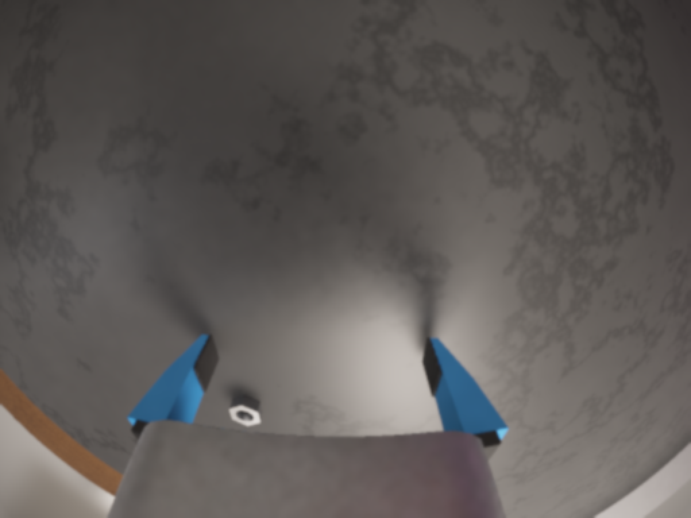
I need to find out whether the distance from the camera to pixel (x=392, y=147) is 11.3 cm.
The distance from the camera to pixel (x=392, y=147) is 10 cm.
